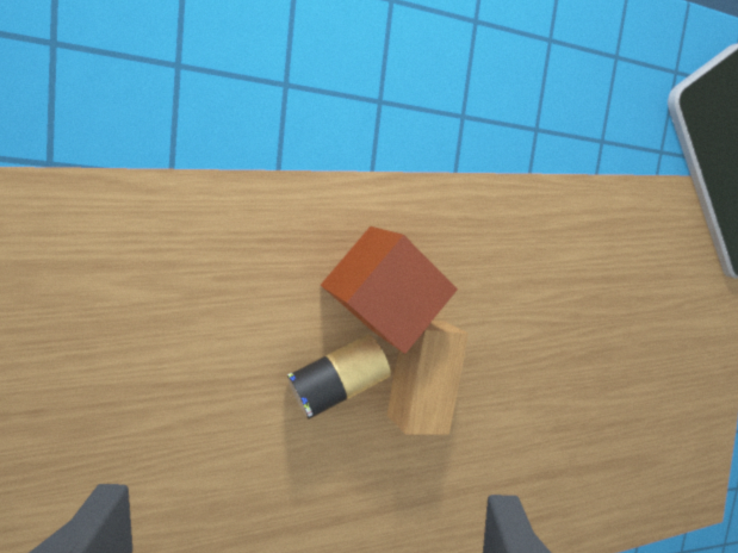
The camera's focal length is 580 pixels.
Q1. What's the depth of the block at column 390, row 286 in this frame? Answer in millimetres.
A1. 280 mm

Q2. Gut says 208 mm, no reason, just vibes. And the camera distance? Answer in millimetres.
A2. 280 mm

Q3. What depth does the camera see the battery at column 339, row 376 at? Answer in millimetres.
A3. 298 mm

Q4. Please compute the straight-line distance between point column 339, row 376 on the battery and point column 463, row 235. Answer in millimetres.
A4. 112 mm

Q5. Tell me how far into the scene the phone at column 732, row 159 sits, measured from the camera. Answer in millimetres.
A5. 401 mm

